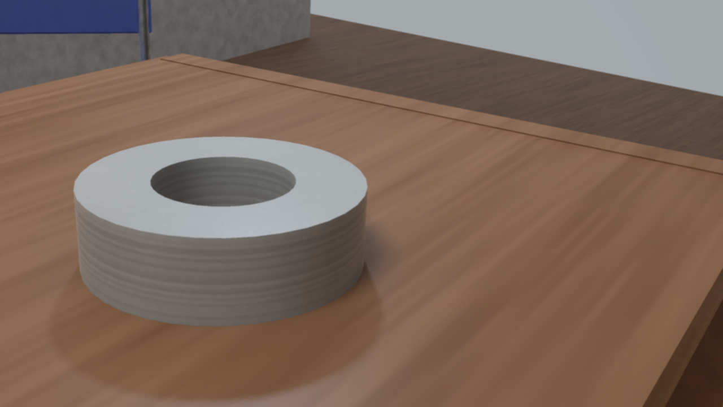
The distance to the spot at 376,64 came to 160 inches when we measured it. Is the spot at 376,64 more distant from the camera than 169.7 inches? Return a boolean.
false
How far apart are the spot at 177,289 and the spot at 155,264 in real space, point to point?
~0.2 inches
